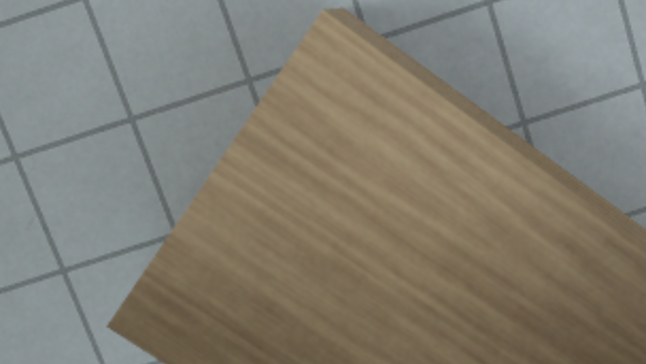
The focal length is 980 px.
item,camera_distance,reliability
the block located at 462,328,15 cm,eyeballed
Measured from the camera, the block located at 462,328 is 13 cm away.
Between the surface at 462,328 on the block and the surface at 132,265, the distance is 9 cm.
